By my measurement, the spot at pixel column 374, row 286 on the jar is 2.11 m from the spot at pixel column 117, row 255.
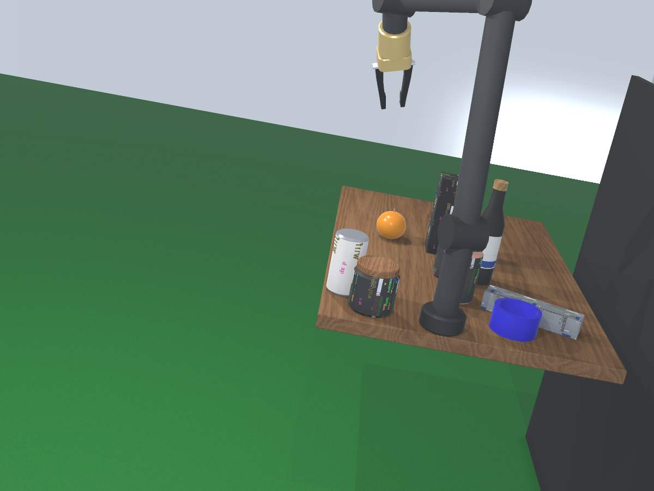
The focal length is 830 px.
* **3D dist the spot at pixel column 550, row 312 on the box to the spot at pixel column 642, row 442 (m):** 0.36
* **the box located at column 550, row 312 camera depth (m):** 1.65
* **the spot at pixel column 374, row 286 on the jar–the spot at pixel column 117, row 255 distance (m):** 2.11
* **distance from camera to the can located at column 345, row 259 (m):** 1.61
